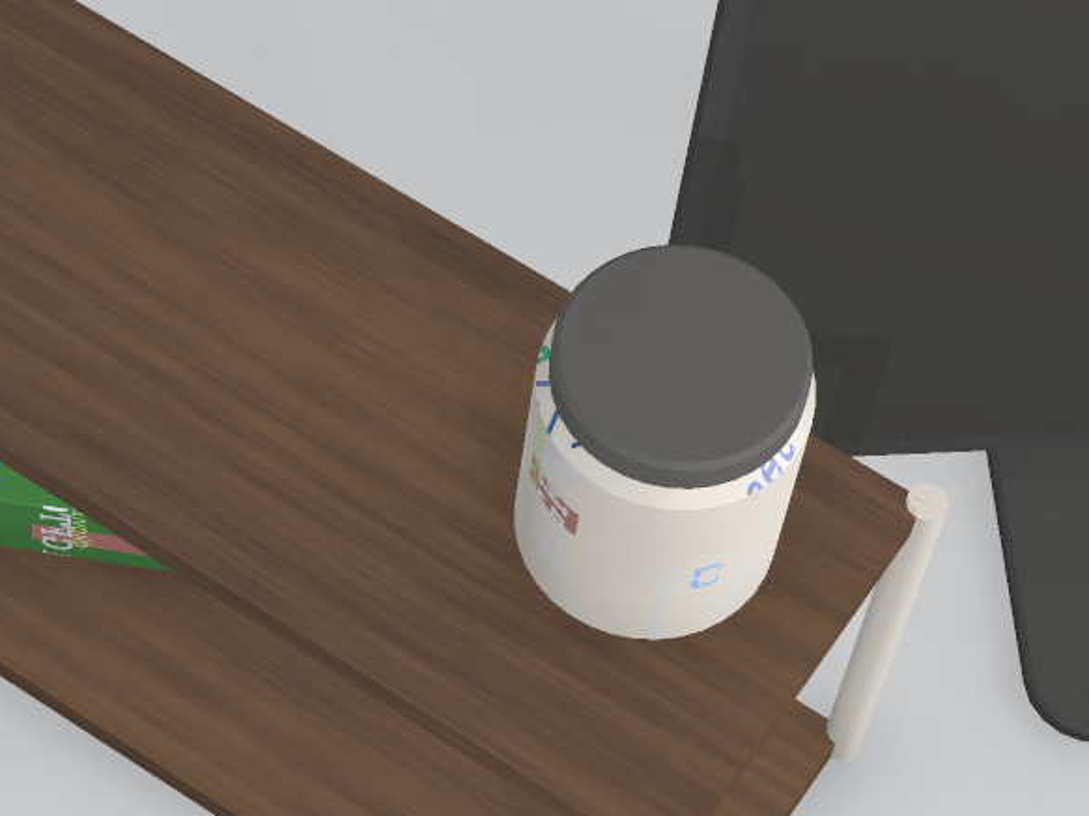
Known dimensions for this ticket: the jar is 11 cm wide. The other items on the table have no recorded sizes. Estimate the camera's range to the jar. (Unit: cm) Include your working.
Actual size = 11.0 cm, as given
Edge pixels: (528, 415), (798, 468)
Size in the image = √((798 − 528)² + (468 − 415)²) = 275 px
Focal length ≈ 3850 px
Distance from the camera = focal length × actual size / size in the image = 3850 × 11.0 / 275 = 154.0 cm
